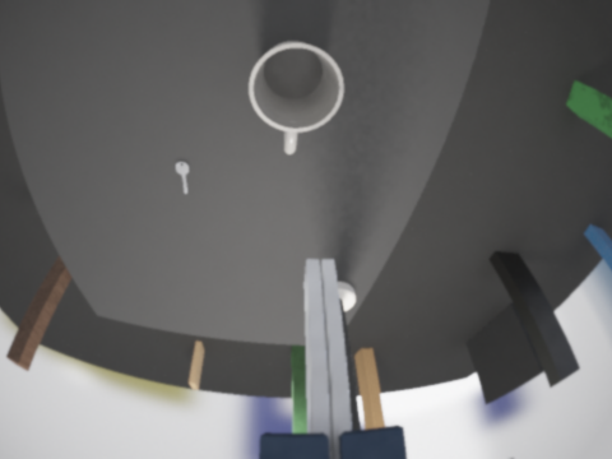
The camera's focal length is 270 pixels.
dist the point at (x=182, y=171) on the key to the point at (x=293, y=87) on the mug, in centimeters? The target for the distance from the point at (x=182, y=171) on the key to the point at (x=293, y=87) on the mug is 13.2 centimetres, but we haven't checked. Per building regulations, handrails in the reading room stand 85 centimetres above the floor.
17.7
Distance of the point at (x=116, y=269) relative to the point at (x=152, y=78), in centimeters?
39
